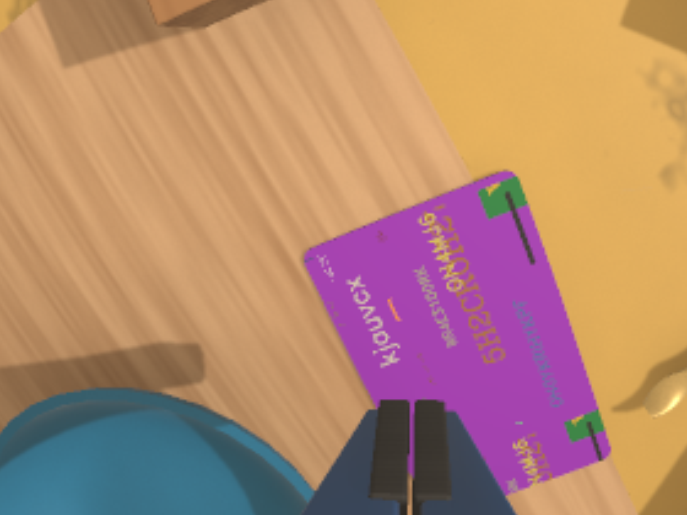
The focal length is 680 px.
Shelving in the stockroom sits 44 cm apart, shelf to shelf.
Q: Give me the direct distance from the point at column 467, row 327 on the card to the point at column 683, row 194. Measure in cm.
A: 6.3 cm.
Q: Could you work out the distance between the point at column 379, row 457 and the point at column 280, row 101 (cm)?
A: 8.7 cm.
